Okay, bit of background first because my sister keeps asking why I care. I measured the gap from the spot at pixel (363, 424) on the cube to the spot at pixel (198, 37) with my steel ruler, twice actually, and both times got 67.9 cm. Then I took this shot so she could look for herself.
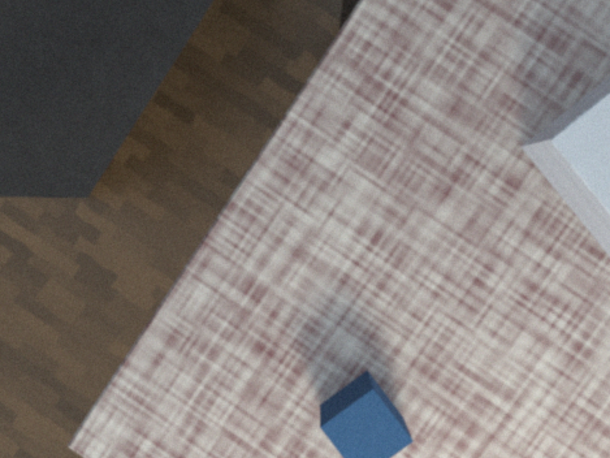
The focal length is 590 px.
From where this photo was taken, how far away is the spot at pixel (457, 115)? roughly 27.4 cm
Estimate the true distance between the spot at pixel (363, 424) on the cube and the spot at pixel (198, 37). 67.9 cm
